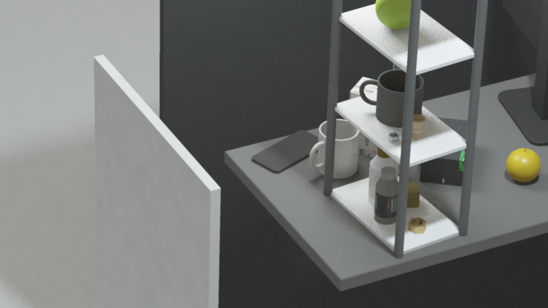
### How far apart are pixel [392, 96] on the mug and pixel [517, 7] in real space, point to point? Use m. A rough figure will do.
0.7 m.

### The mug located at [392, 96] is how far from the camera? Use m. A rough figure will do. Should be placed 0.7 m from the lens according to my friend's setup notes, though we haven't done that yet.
4.5 m.

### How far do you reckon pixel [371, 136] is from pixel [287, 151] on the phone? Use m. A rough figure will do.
0.4 m.

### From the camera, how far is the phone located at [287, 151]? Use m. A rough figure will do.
4.9 m.

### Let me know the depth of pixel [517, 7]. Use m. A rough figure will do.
5.1 m.

